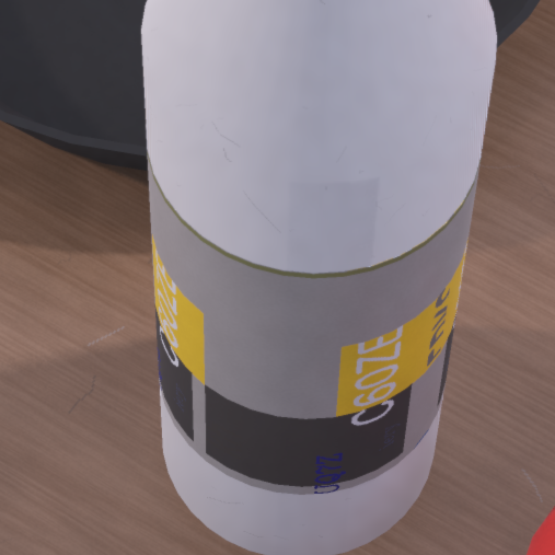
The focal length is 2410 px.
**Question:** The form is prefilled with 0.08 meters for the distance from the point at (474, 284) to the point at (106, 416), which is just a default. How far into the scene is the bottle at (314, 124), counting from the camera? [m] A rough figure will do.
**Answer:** 0.49

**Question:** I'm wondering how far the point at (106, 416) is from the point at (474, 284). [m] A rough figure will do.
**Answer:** 0.11

